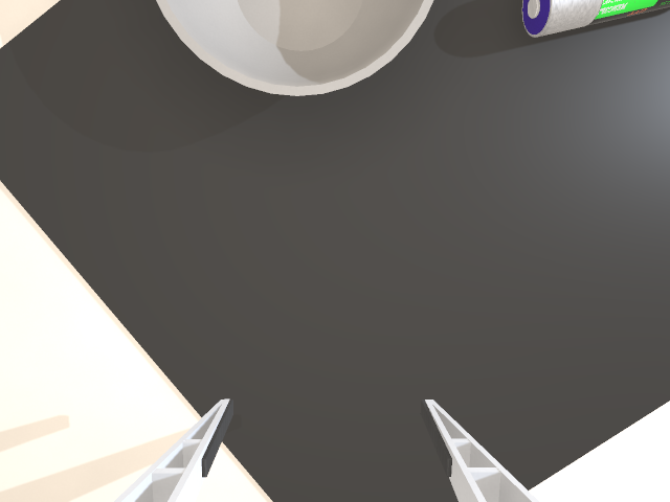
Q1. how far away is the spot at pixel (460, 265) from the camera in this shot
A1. 177 mm

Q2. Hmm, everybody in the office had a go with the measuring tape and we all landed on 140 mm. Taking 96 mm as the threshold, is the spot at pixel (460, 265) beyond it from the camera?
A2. yep

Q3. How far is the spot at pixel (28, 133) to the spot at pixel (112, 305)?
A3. 62 mm

